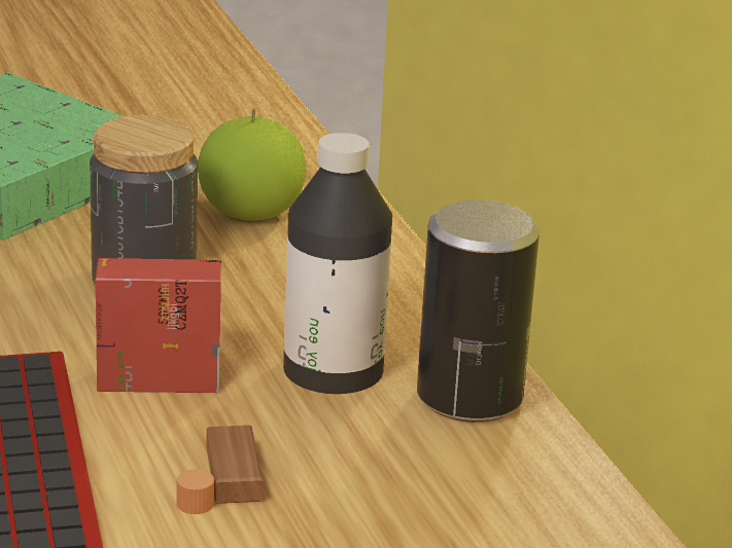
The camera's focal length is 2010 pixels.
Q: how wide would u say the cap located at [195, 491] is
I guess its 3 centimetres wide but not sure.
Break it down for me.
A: Depth ≈ 111.9 cm
Edges: (176, 491), (213, 491)
Apparent size = 213 − 176 = 37 px
True size = depth × apparent size ÷ focal length = 111.9 × 37 ÷ 2010 = 2.1 cm
